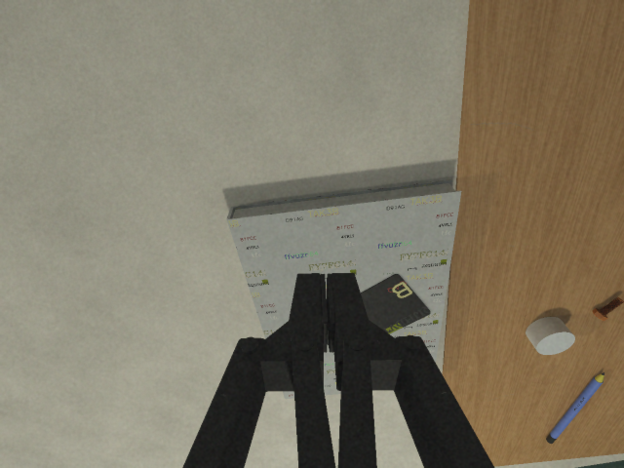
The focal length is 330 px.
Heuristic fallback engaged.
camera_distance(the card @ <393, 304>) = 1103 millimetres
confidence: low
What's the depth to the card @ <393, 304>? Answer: Maybe 250 millimetres.
